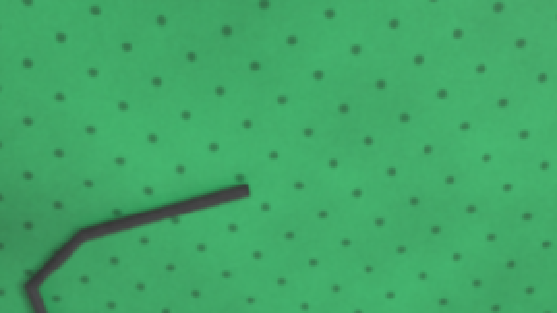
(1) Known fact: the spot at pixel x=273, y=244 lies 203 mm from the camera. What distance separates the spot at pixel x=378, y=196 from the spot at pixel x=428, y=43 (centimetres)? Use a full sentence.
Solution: The 3D distance between the spot at pixel x=378, y=196 and the spot at pixel x=428, y=43 comes to 4 cm.
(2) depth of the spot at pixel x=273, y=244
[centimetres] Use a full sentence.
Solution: The depth at the spot at pixel x=273, y=244 is 20.3 cm.
